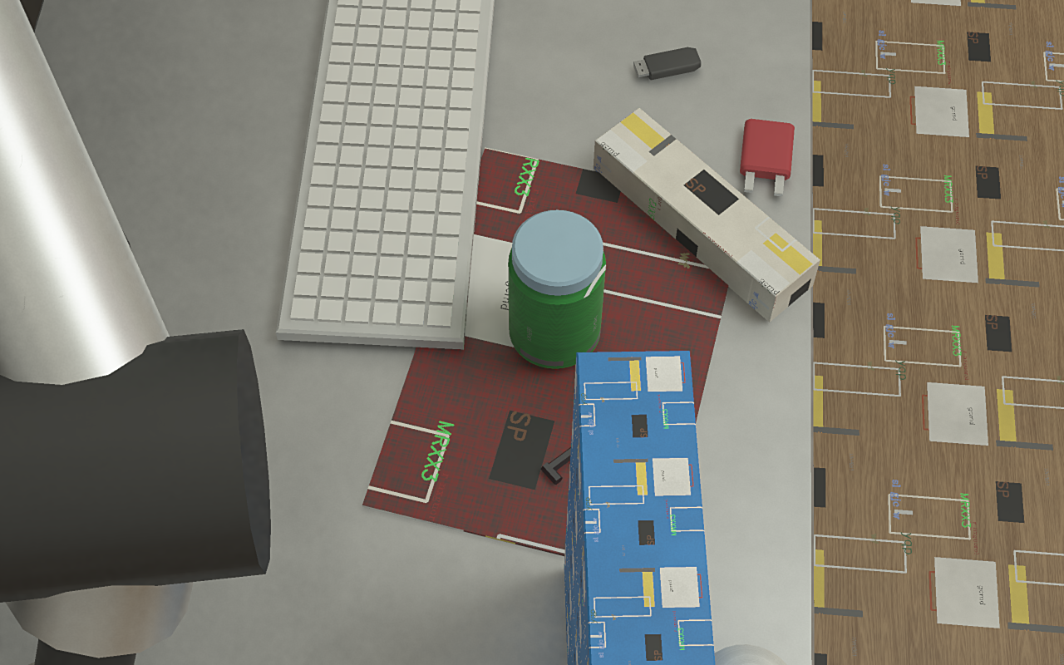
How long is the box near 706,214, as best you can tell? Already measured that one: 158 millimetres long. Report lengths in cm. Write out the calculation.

True size = 15.8 cm (your figure)
No estimate is needed, so the answer is 15.8 cm.
